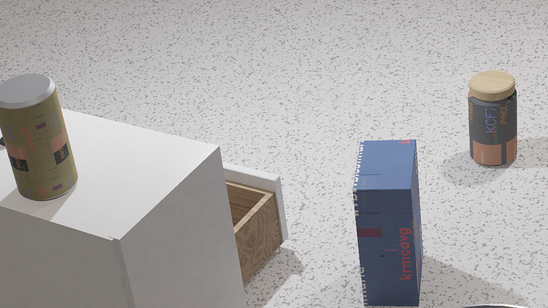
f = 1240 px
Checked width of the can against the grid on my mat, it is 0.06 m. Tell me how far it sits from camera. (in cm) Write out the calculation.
Actual size ≈ 6.0 cm (as stated)
Endpoints: (5, 145), (66, 129)
Size in pixels = √((66 - 5)² + (145 - 129)²) = 63 px
Distance from the camera = focal length × actual size / size in pixels = 1240 × 6.0 / 63 = 118.1 cm
